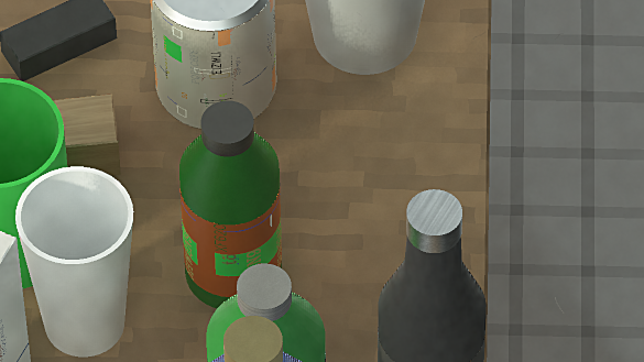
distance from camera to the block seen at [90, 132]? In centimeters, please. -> About 263 cm
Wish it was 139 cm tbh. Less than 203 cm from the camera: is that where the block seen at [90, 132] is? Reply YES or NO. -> NO
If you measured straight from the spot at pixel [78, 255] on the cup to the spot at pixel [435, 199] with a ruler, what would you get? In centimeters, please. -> About 30 cm
